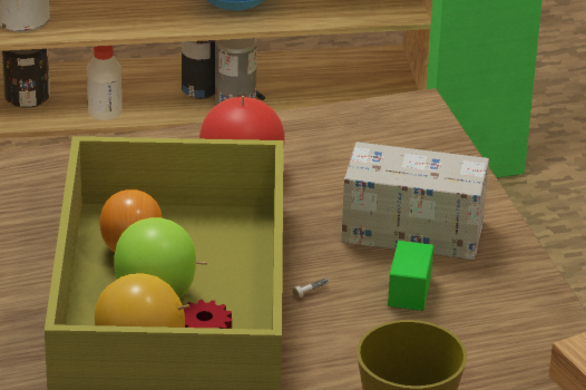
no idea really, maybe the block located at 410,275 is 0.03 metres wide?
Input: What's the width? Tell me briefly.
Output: It measures about 0.04 metres.
